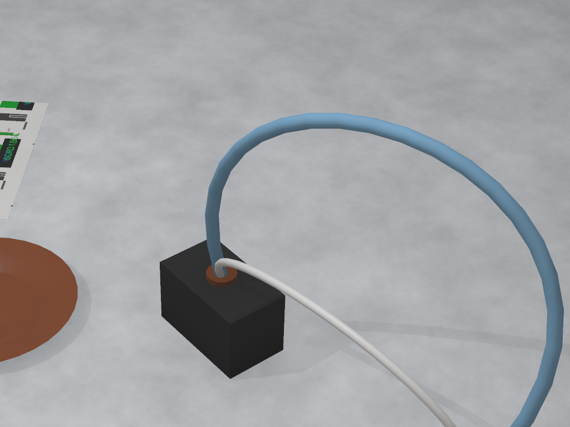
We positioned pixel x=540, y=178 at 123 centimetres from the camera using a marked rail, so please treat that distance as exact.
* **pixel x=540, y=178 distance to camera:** 123 centimetres.
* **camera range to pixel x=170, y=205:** 118 centimetres.
